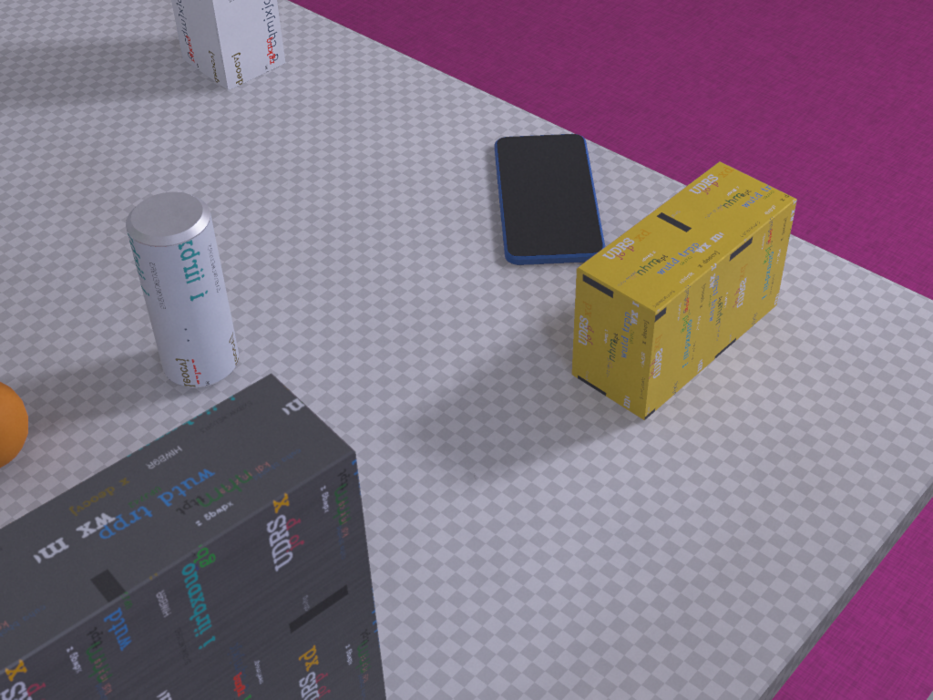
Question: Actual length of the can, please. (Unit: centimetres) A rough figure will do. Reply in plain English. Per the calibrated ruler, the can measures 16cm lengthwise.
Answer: The longest visible dimension of the can is 16cm.

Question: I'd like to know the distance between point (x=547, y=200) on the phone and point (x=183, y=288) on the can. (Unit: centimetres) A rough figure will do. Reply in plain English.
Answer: The Euclidean distance from point (x=547, y=200) on the phone to point (x=183, y=288) on the can measures 37cm.

